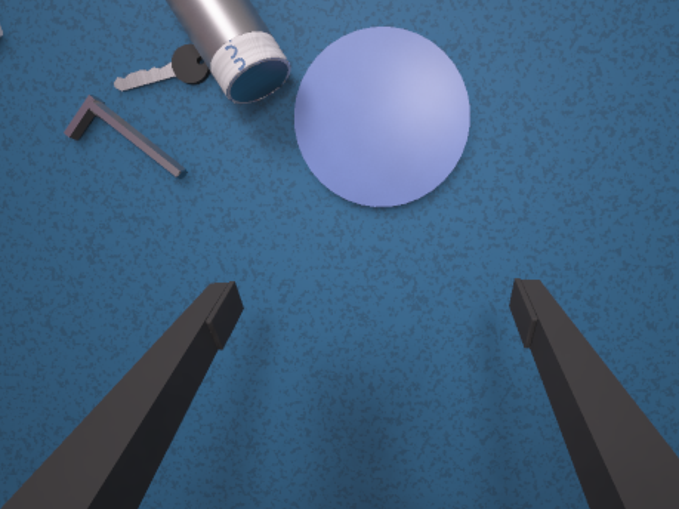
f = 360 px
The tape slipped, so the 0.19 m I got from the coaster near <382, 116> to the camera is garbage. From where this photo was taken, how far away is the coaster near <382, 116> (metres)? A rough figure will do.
The camera is 0.18 m from the coaster near <382, 116>.
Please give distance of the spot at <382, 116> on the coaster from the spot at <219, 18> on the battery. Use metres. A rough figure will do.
About 0.08 m apart.
